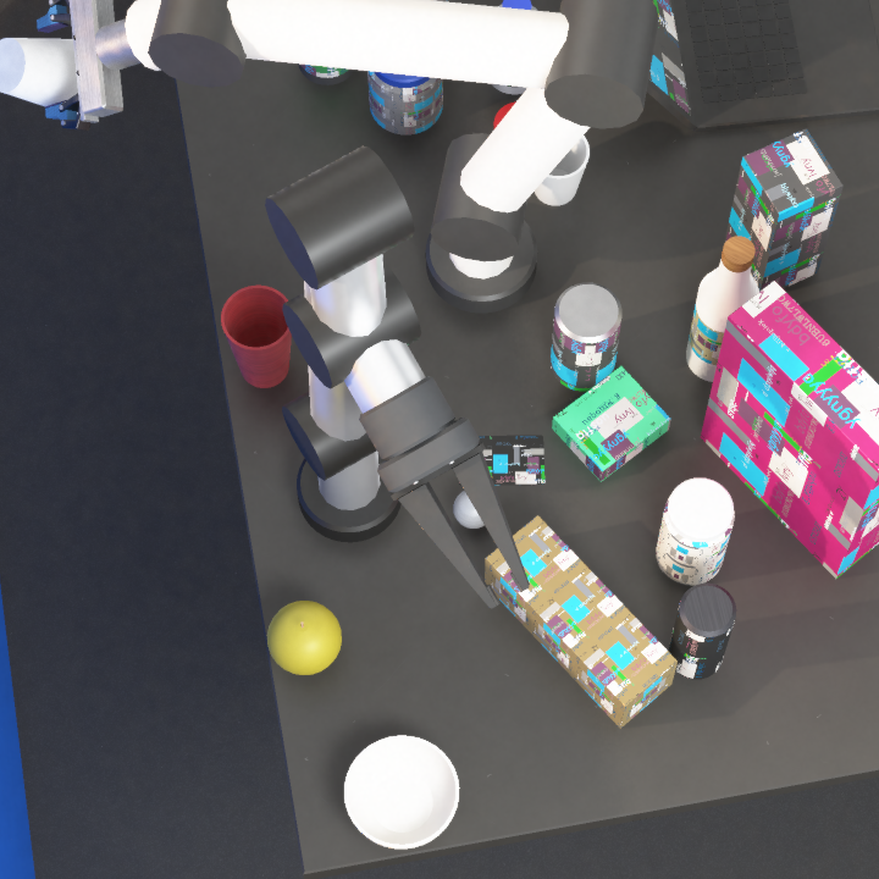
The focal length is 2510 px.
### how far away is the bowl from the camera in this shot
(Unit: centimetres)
Around 237 cm

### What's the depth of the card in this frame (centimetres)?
Around 251 cm

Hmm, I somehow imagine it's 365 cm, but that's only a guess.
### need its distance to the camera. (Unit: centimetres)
Around 251 cm

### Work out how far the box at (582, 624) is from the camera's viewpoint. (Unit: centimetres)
Around 237 cm

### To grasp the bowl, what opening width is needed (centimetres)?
Around 11 cm

